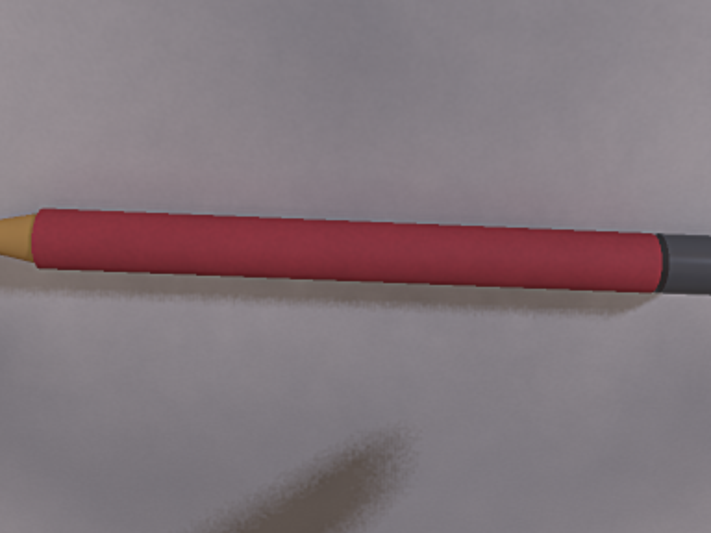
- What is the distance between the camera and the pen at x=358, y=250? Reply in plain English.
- Measured from the camera, the pen at x=358, y=250 is 112 mm away.
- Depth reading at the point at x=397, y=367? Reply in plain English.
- Relative to the camera, the point at x=397, y=367 sits at a depth of 136 mm.
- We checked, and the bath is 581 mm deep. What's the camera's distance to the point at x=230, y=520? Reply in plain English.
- Seen from the camera, the point at x=230, y=520 lies at a depth of 162 mm.
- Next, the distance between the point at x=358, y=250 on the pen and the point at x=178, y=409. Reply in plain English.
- As the crow flies, the point at x=358, y=250 on the pen to the point at x=178, y=409 is 50 mm.
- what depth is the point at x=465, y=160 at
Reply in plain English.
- In camera coordinates, the point at x=465, y=160 has a depth of 112 mm.
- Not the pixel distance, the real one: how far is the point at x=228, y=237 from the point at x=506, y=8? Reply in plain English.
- Going straight from the point at x=228, y=237 to the point at x=506, y=8 covers 46 mm.
